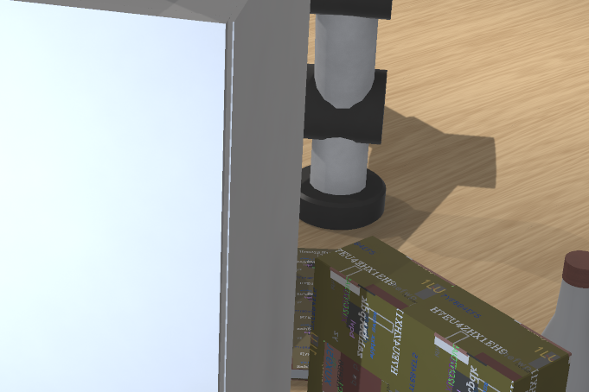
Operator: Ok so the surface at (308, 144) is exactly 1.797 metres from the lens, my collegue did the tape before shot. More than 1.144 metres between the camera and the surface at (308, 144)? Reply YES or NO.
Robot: YES
